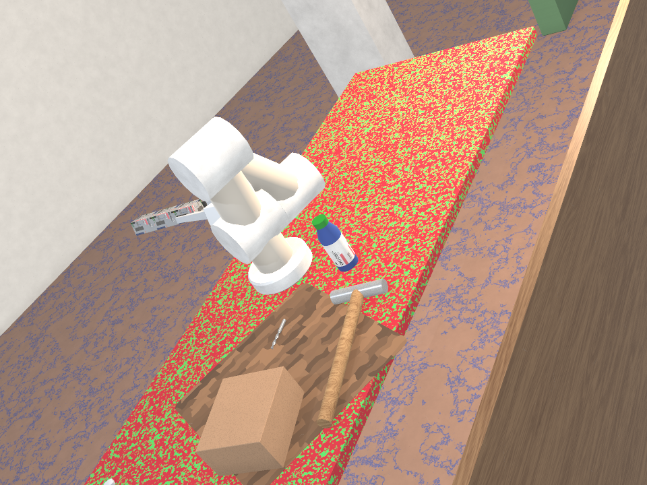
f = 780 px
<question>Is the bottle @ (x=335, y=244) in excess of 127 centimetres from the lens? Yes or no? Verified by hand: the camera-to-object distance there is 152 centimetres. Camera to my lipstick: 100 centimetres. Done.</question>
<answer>Yes</answer>
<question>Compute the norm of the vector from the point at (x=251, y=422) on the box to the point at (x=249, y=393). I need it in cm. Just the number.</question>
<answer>7</answer>
